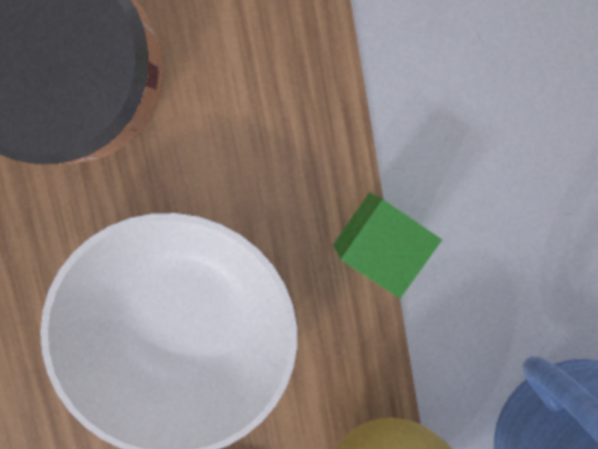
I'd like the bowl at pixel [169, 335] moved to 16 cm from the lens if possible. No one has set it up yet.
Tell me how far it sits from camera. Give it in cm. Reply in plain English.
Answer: Seen from the camera, the bowl at pixel [169, 335] lies at a depth of 23.9 cm.
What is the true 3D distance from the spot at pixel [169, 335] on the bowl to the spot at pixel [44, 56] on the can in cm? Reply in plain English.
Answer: The spot at pixel [169, 335] on the bowl and the spot at pixel [44, 56] on the can are 13.3 cm apart.
